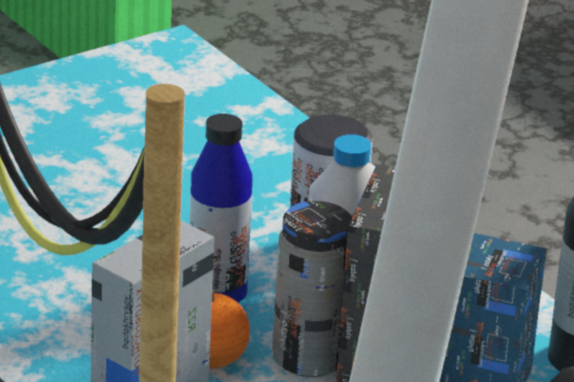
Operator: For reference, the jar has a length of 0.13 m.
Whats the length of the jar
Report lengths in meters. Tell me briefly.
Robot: 0.13 m, as you mentioned.
